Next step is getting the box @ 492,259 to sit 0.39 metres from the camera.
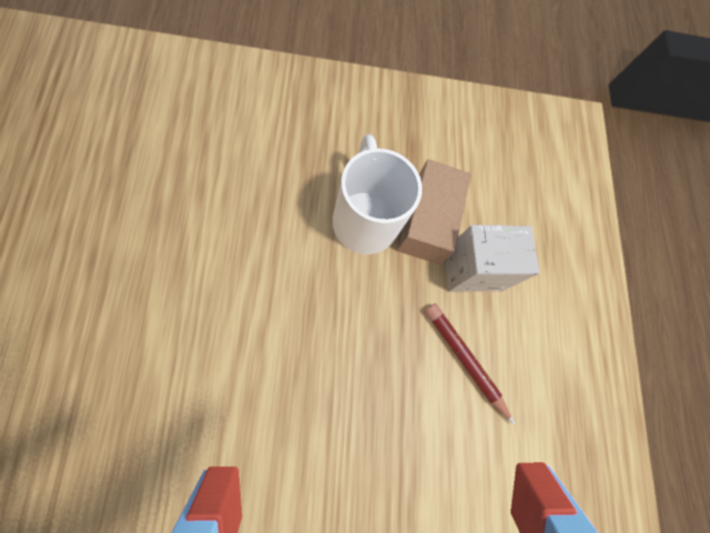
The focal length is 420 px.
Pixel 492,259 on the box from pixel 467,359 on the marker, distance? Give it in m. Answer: 0.11 metres
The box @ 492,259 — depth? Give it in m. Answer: 0.41 metres
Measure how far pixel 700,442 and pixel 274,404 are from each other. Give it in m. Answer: 1.39 metres
